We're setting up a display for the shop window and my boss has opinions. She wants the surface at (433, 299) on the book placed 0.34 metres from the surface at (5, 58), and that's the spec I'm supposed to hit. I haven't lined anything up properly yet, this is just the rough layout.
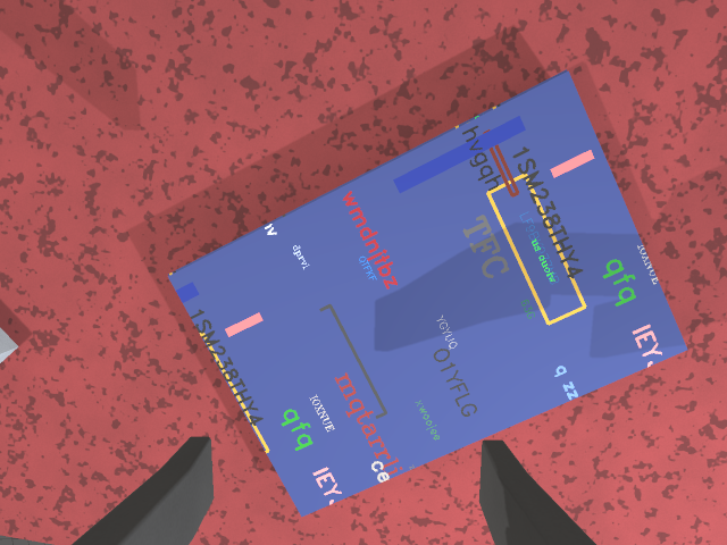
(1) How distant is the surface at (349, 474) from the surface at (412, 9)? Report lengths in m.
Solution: 0.229
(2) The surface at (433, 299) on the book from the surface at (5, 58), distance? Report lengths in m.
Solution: 0.244
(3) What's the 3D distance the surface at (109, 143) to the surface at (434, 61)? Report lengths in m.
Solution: 0.167
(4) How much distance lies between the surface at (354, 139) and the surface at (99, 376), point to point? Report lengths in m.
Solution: 0.188
